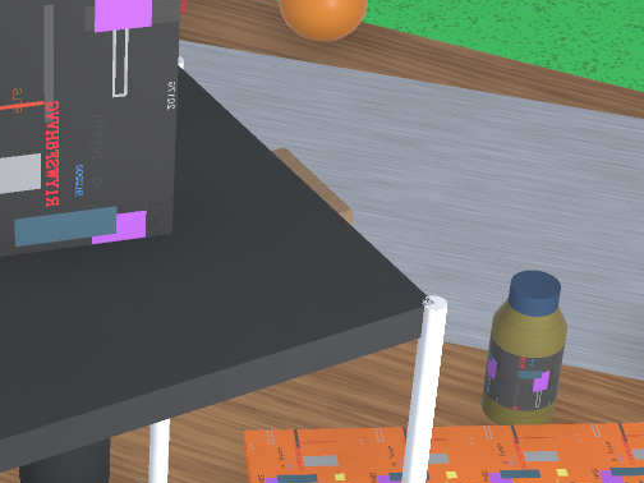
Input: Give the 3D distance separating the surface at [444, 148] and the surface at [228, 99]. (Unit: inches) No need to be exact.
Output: 7in
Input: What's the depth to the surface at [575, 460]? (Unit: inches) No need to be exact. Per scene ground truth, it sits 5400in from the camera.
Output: 5400in can't be right. It looks like about 54in.
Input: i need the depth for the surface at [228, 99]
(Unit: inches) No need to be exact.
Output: 67in
